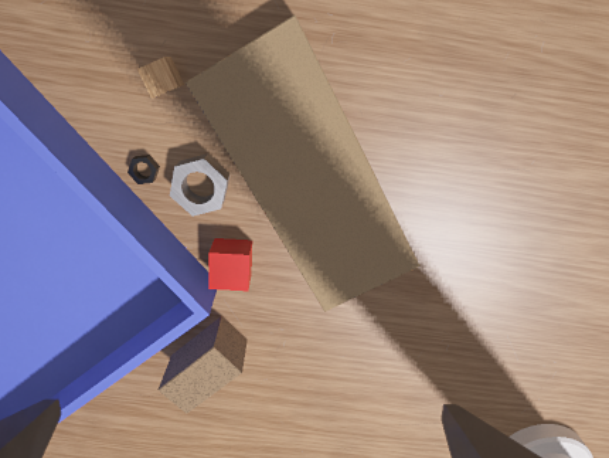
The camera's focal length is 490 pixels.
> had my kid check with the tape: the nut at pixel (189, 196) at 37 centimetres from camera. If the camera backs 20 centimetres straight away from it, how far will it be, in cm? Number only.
57
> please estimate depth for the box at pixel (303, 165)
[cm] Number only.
34.8
